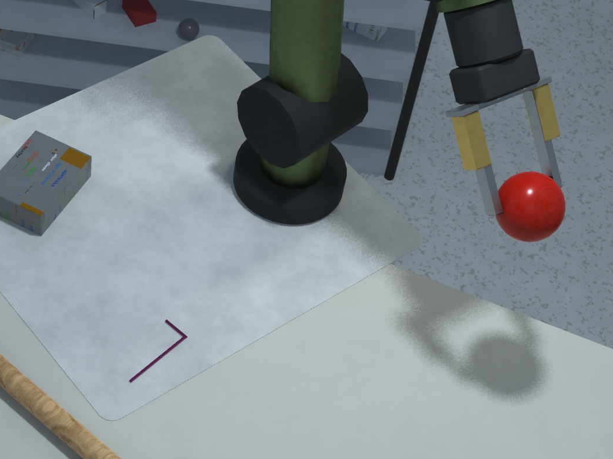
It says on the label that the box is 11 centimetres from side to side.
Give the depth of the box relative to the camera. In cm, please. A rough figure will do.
Along the camera's viewing axis, the box is 162 centimetres out.
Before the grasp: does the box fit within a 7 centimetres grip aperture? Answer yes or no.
no
